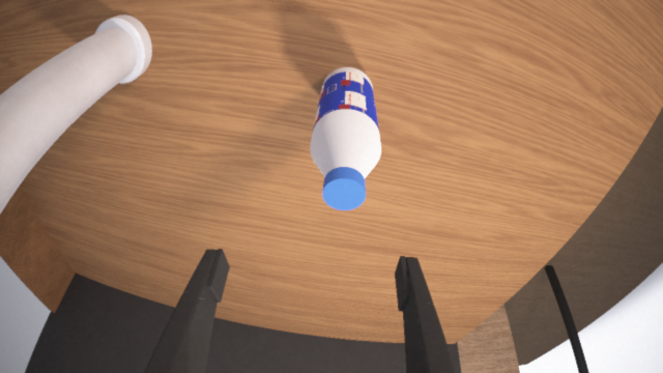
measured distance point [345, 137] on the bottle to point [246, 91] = 0.187 m
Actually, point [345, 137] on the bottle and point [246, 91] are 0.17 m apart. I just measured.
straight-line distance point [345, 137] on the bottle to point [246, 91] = 0.17 m
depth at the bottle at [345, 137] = 0.208 m
